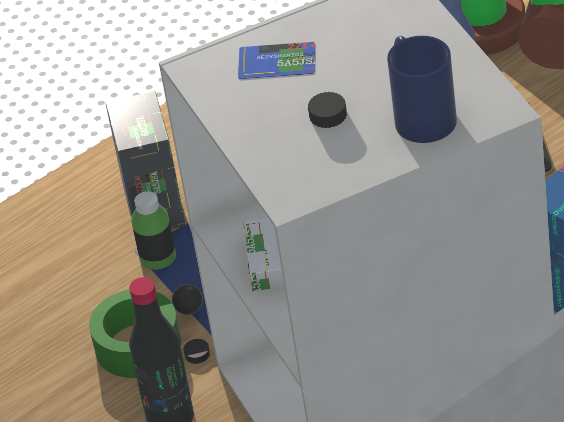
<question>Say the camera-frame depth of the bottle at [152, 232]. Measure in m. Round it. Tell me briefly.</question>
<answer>The depth of the bottle at [152, 232] is 3.5 m.</answer>
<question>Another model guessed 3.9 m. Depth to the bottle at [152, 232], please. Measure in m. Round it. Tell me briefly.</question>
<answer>The bottle at [152, 232] is at a depth of 3.5 m.</answer>
